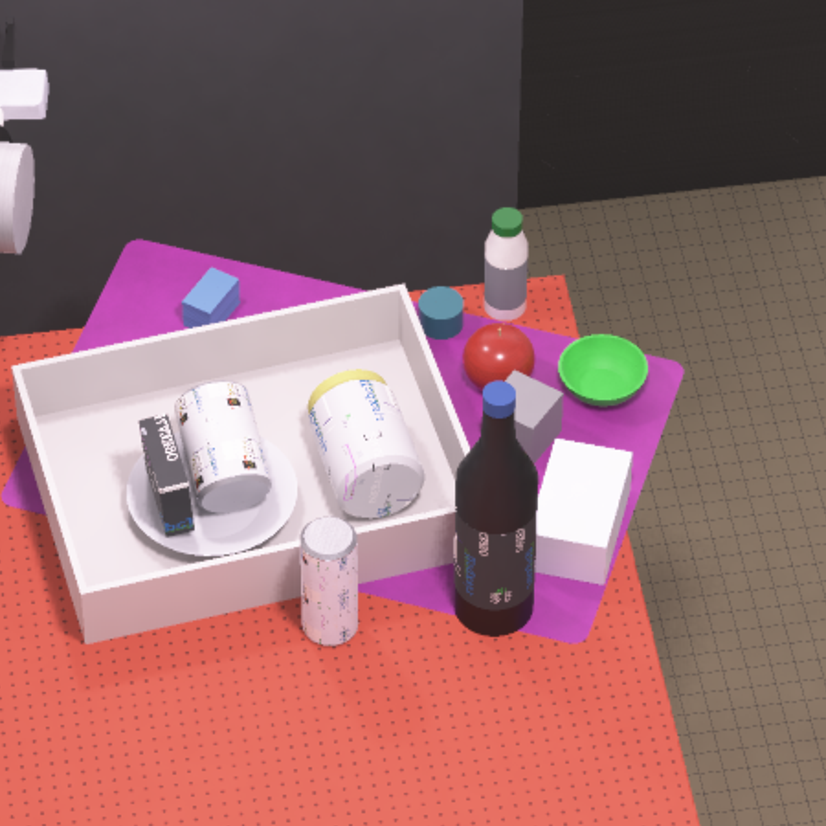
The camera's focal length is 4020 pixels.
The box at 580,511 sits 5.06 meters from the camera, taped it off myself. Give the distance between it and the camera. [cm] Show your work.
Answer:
Depth = 506.0 cm (as stated)
There's nothing to calculate: the depth is 506.0 cm.
